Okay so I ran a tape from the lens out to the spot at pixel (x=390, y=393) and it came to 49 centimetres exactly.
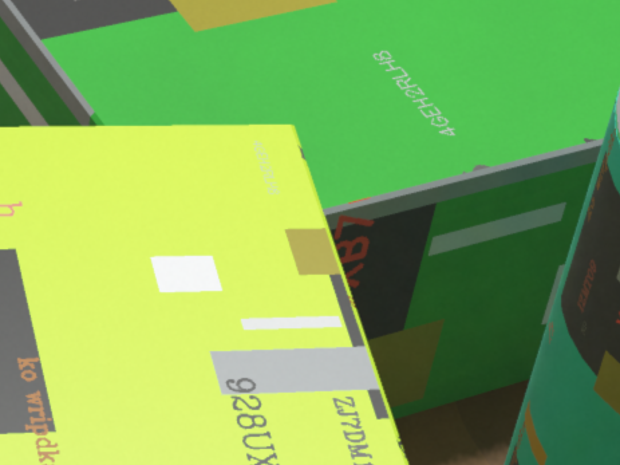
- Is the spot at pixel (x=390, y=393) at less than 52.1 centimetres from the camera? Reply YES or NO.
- YES.
